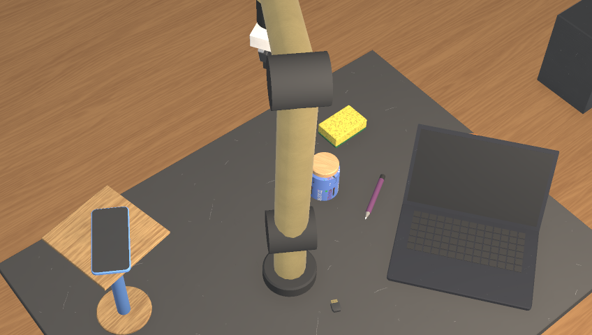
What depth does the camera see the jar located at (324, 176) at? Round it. ~214 cm
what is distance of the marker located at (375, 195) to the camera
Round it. ~221 cm
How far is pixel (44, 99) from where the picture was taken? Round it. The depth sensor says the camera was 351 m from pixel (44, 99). It looks closer to 351 cm, so I'd double-check that 351 m.
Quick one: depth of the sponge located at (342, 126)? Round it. ~233 cm
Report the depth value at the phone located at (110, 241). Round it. ~177 cm
